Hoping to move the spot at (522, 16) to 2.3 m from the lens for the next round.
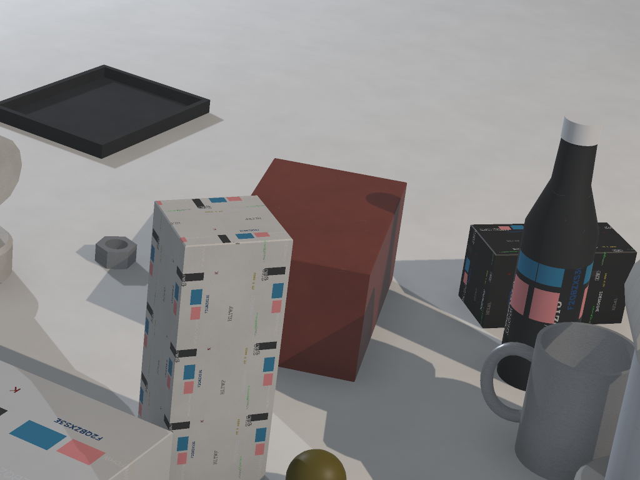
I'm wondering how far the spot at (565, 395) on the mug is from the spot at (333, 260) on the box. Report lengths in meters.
0.217 m
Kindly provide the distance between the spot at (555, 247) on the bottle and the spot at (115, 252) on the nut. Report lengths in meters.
0.401 m
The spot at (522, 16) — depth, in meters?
2.262 m
